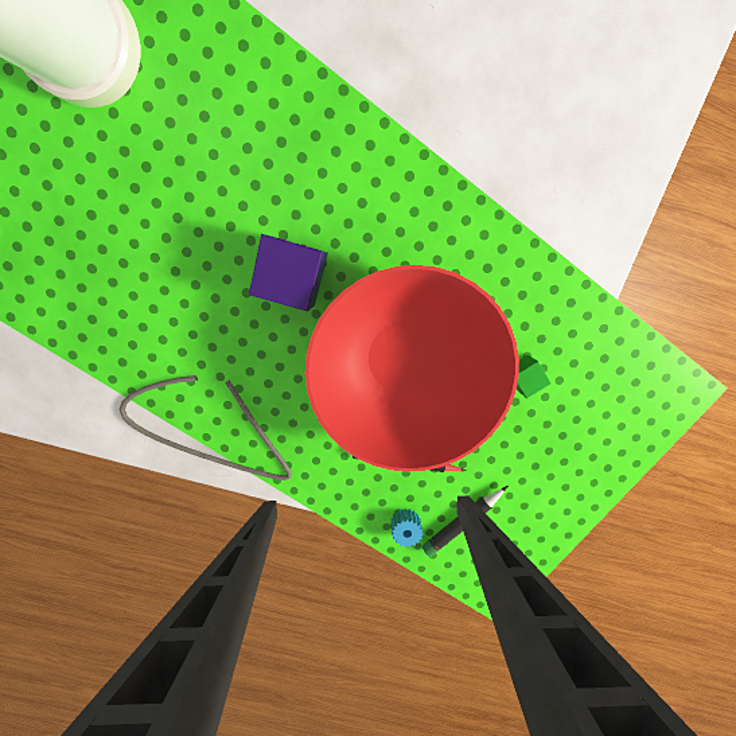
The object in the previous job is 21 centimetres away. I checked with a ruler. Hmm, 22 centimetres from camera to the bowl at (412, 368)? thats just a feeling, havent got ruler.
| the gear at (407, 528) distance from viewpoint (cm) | 41 |
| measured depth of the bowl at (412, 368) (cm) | 39 |
